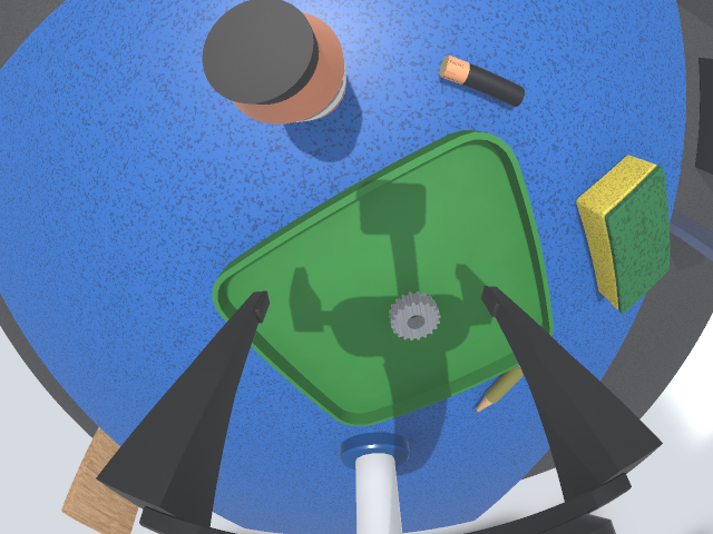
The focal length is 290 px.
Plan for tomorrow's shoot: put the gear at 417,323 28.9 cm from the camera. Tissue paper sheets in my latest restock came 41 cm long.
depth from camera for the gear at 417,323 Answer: 21.3 cm.
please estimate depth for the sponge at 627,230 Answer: 14.3 cm.
